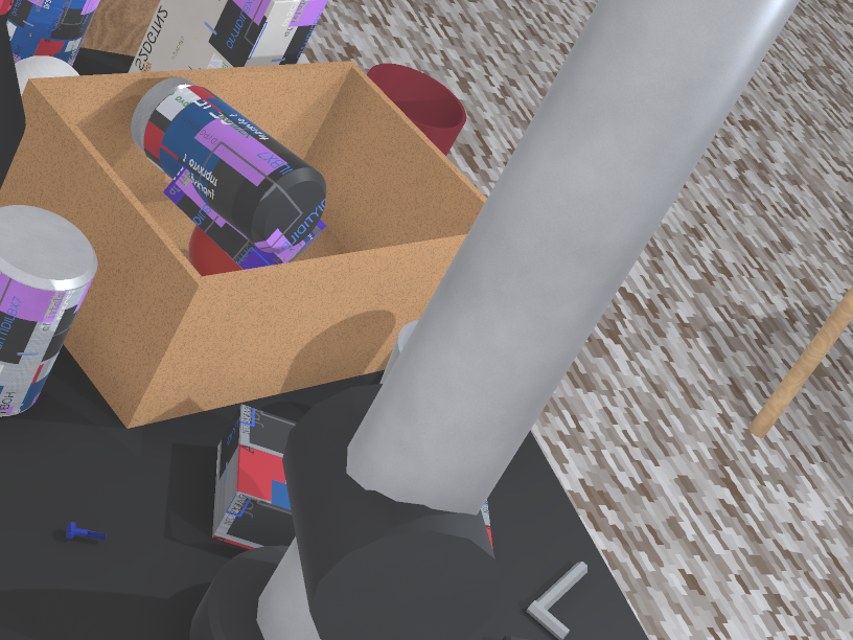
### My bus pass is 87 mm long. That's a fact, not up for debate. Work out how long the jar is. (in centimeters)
15 centimeters.

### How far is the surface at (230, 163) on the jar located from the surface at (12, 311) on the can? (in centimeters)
19.2 centimeters.

